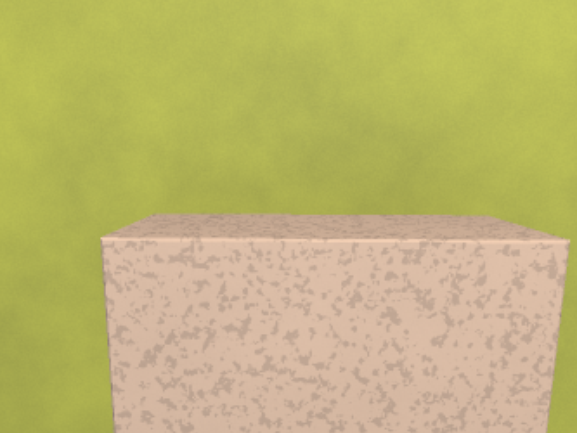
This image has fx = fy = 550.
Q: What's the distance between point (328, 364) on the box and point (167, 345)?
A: roughly 4.7 centimeters
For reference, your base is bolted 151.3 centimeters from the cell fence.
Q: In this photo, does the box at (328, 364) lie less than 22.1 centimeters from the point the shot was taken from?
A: yep
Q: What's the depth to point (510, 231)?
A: roughly 17.4 centimeters
